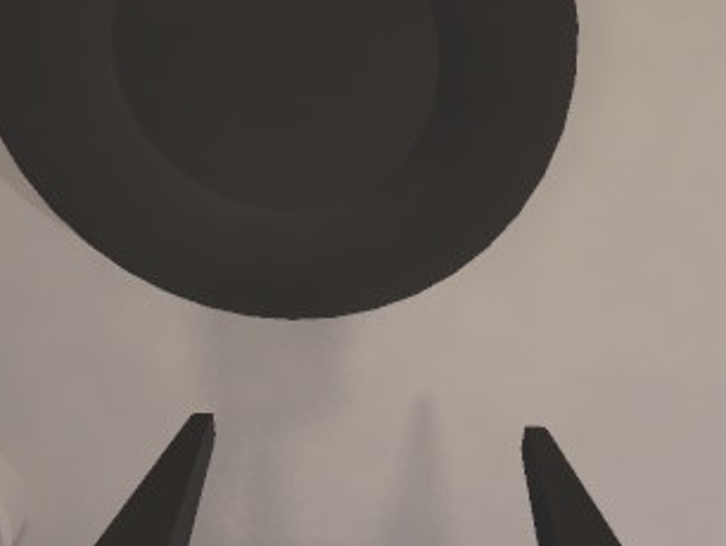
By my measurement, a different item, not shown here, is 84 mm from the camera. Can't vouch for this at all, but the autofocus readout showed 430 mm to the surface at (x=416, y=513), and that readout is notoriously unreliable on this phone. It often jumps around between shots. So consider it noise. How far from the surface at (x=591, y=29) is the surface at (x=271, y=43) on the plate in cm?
9.2 cm
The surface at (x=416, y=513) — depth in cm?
33.2 cm
